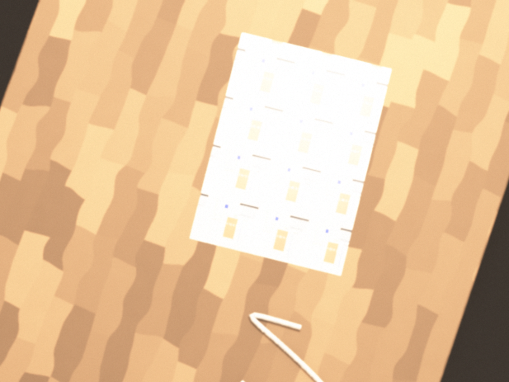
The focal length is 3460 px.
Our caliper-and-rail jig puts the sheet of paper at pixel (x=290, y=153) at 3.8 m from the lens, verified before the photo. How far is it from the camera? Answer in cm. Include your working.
Distance from the camera = 380.0 cm (as stated)
So the depth is 380.0 cm.
